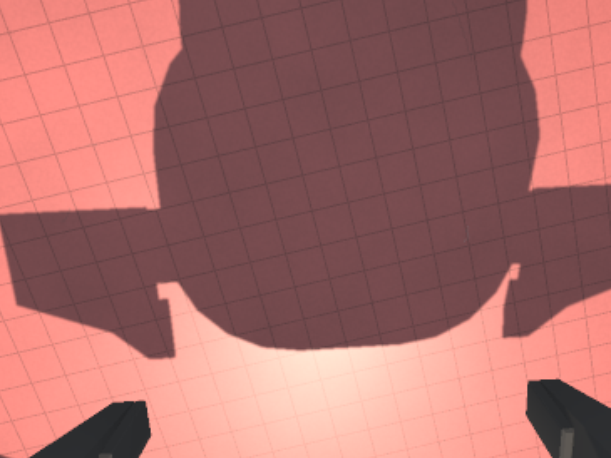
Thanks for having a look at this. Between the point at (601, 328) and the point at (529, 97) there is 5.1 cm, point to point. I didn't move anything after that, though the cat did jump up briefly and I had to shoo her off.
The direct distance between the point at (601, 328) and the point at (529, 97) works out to 5.1 cm.
